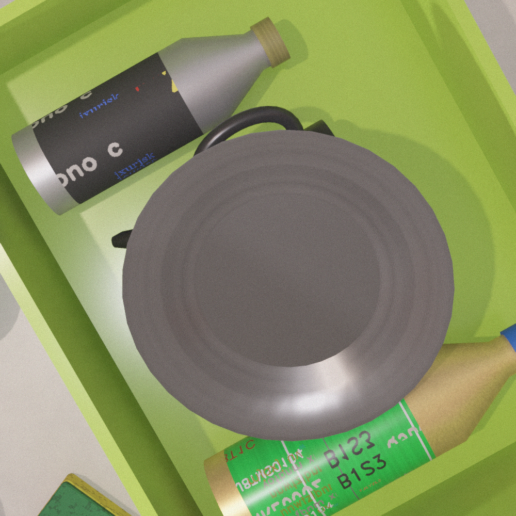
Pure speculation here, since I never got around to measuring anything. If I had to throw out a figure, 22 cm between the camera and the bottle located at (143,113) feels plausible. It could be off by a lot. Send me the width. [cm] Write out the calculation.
Distance: about 68.6 cm
Edges: (131, 66), (178, 148)
Span in the image = sqrt((178 - 131)^2 + (148 - 66)^2) = 95 px
Focal length: about 1100 px
True span = distance * span in the image / focal length = 68.6 * 95 / 1100 = 5.9 cm
